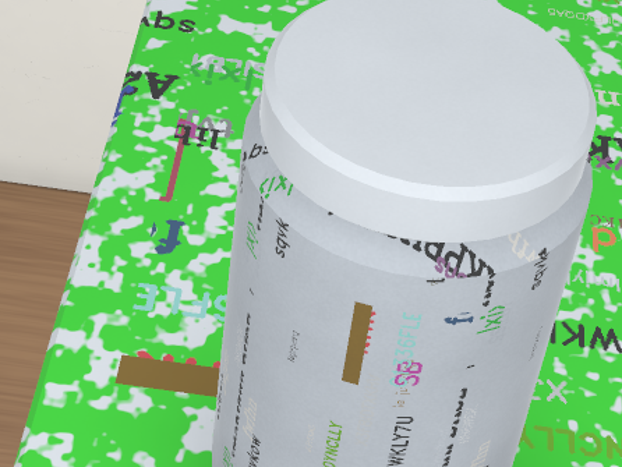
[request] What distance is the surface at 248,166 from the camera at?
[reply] About 34.9 centimeters
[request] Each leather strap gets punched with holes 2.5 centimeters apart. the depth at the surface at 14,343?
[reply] About 162.8 centimeters
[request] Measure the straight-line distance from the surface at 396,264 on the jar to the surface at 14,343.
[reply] About 133.5 centimeters
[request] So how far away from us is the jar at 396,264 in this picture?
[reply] About 33.1 centimeters
